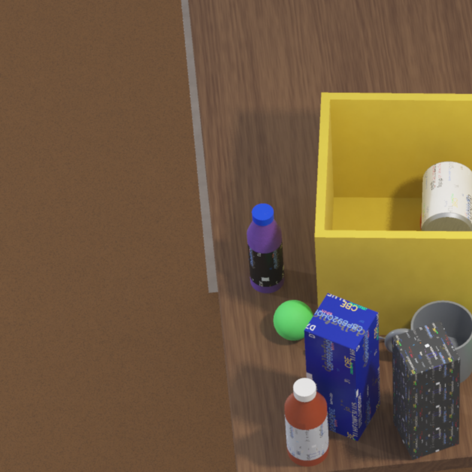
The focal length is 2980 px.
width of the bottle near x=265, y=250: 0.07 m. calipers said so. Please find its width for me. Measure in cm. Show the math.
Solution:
Actual span = 7.0 cm (given)
There's nothing to calculate: the width is 7.0 cm.
